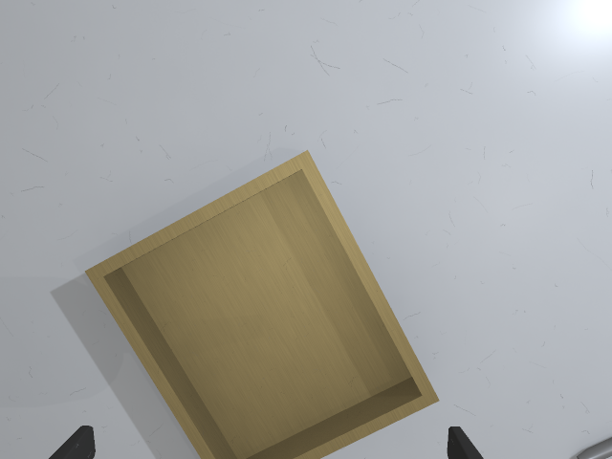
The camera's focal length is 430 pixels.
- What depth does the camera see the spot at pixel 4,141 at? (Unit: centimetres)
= 21.3
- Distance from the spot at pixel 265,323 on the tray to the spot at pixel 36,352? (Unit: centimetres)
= 12.4
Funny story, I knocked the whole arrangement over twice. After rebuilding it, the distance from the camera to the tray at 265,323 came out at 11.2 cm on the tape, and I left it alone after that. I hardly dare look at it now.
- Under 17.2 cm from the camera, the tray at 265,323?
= yes
